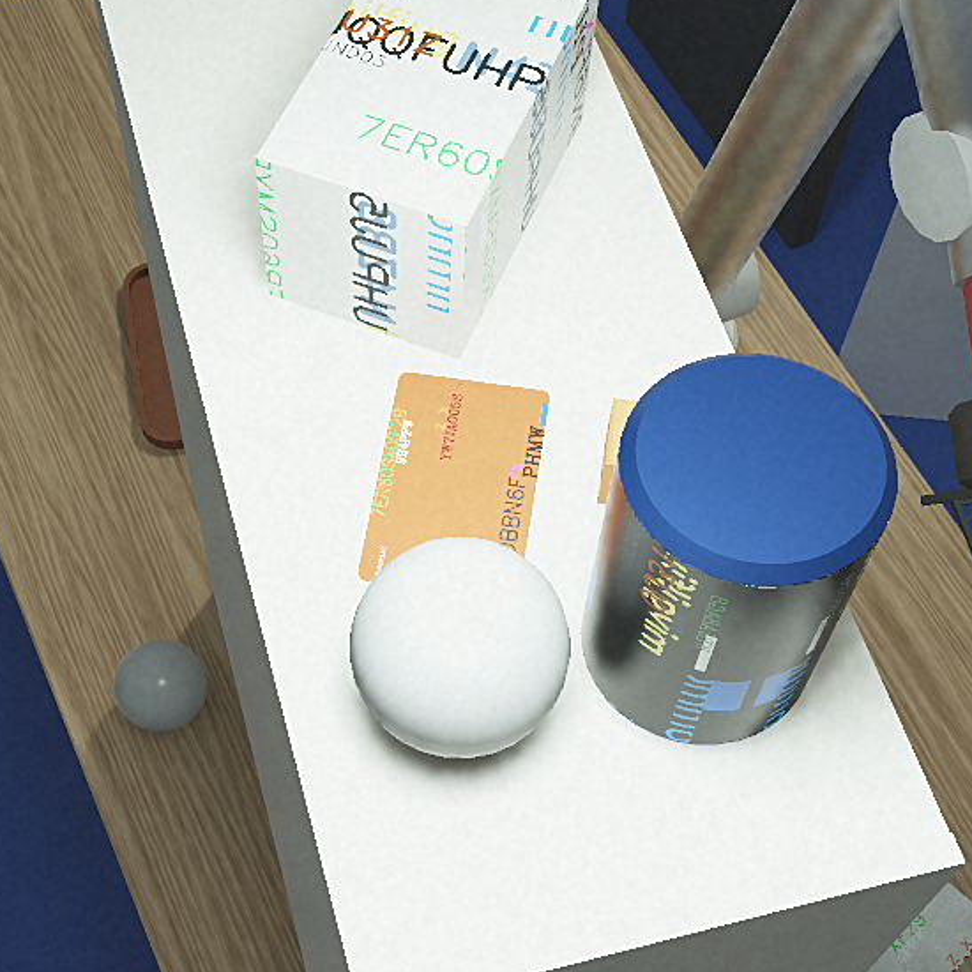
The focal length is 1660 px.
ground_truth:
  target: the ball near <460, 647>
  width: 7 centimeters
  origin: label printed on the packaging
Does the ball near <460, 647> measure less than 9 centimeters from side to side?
Yes.
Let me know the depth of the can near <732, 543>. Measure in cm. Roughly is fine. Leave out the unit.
47
